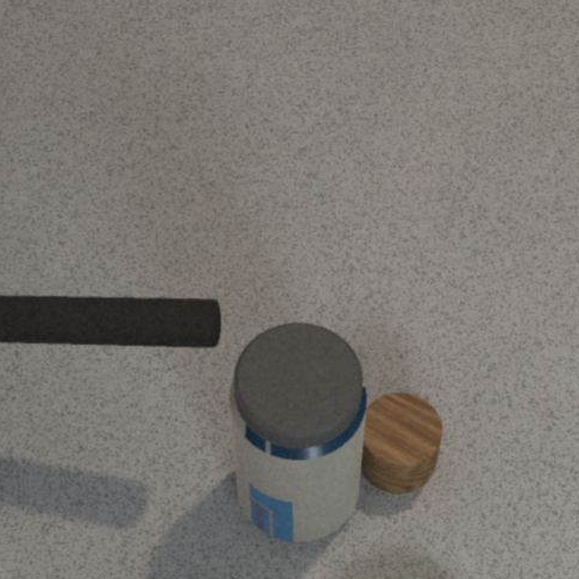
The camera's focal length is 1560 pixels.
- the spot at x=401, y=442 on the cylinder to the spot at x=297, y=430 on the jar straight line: 10.8 centimeters
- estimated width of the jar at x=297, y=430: 5.8 centimeters
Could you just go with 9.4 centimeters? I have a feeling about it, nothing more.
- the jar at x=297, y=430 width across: 5.8 centimeters
